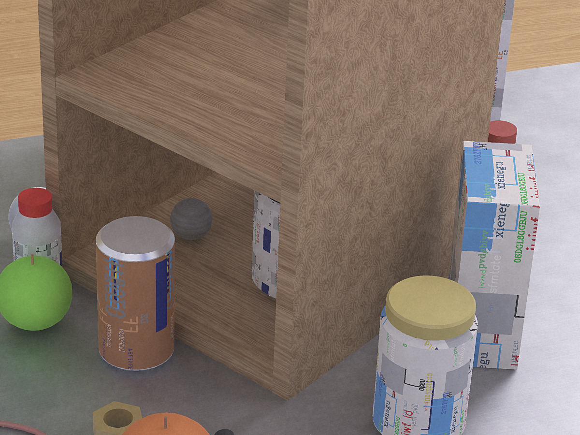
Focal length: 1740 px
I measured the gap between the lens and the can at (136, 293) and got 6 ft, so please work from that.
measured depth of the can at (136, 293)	6 ft
